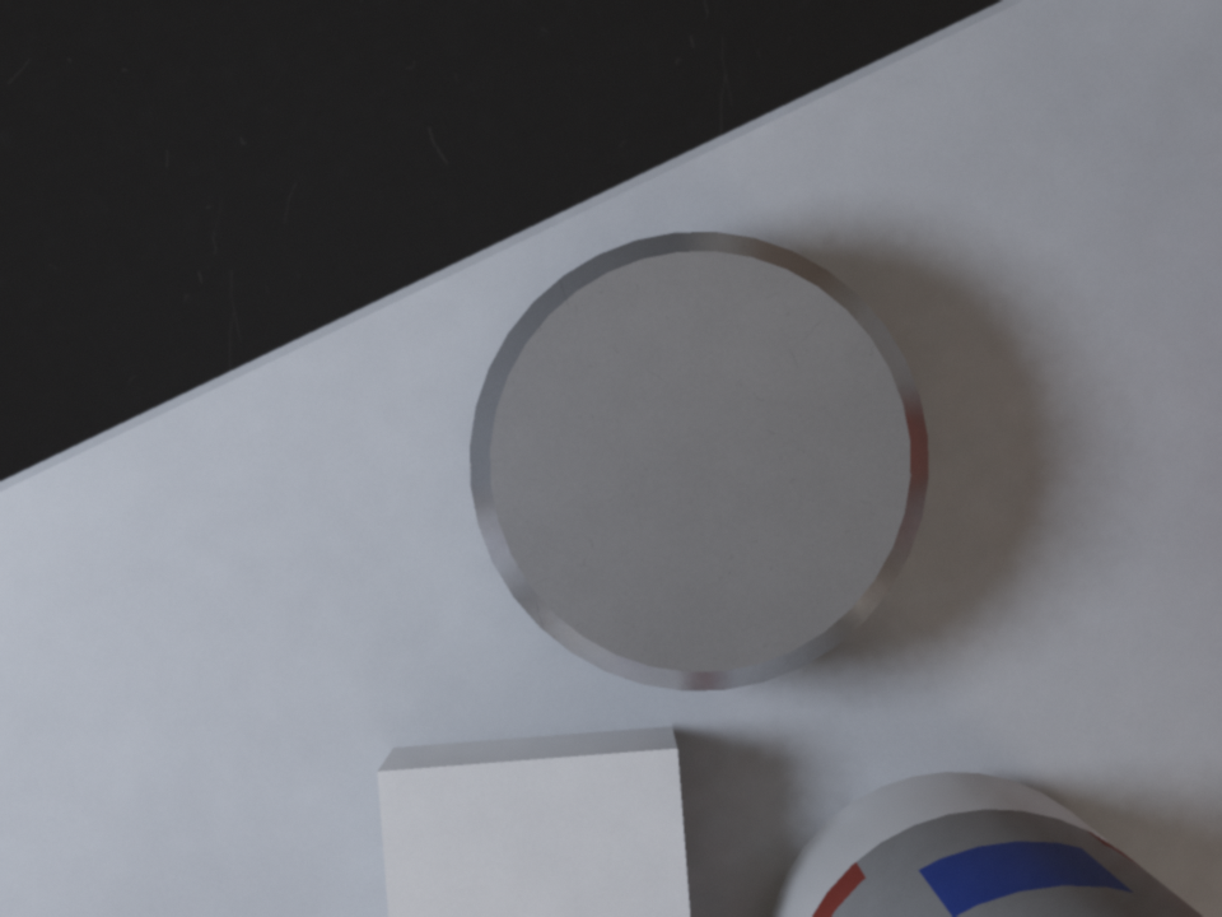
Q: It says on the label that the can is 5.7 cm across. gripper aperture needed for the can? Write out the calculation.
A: True size = 5.7 cm (your figure)
Answer: 5.7 cm
